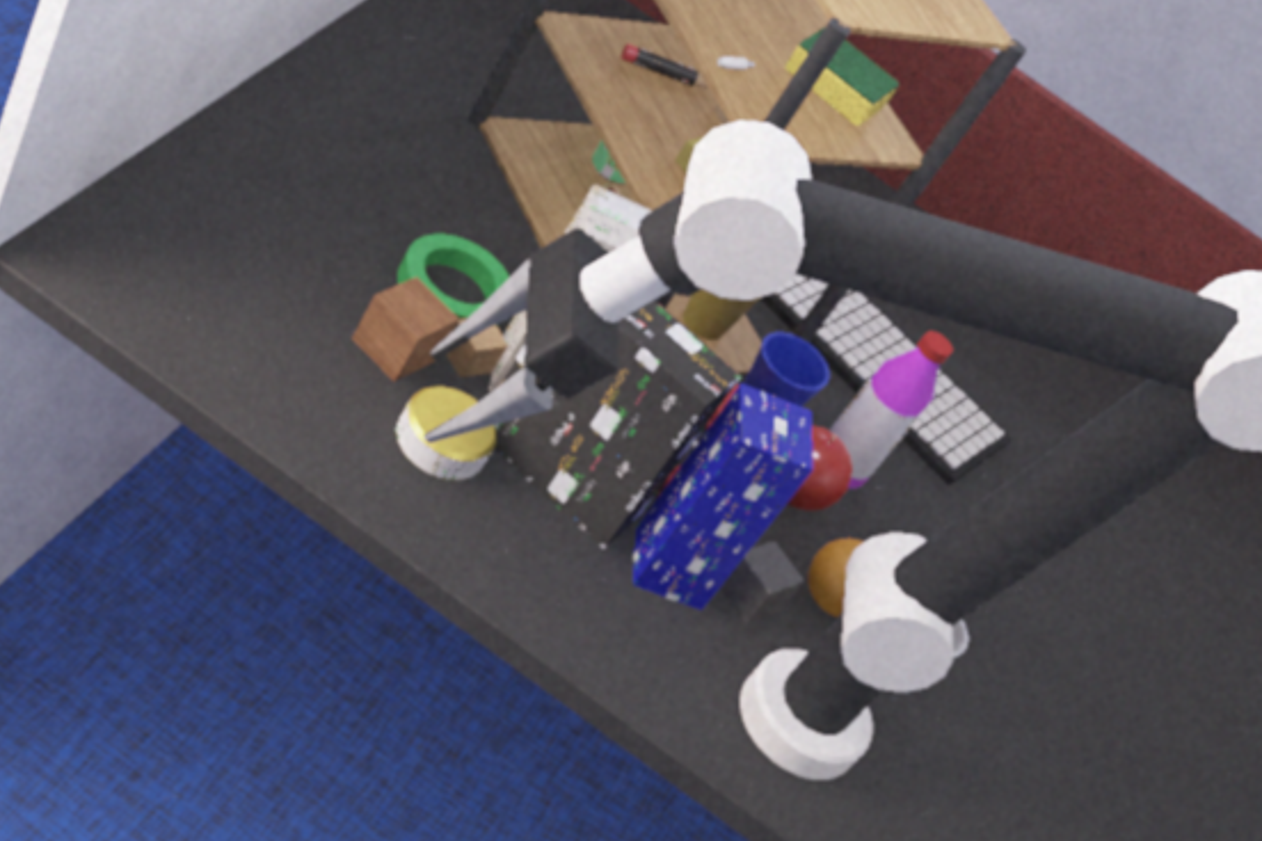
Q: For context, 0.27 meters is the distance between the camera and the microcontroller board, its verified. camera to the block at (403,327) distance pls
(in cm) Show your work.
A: Physical size ~ 8.1 cm
Opposite edges: (373, 359), (436, 296)
Apparent size = sqrt((436 - 373)**2 + (359 - 296)**2) = 89 px
Focal length ~ 1980 px
Distance = focal length * physical size / apparent size = 1980 * 8.1 / 89 = 180.2 cm
